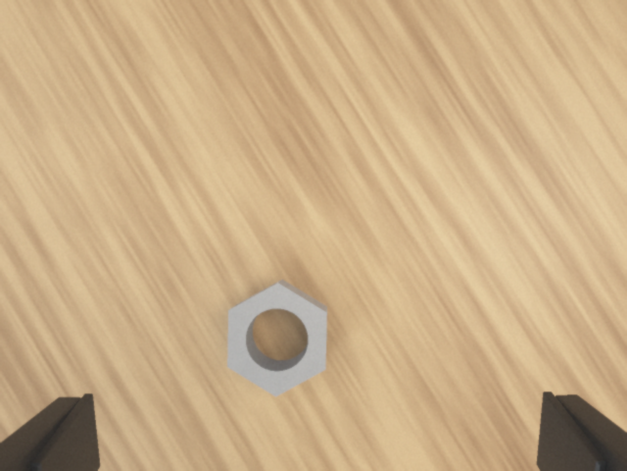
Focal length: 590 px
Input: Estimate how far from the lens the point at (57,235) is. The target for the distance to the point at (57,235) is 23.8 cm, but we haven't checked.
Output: Approx. 25.3 cm
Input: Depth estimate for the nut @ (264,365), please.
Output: Approx. 23.3 cm
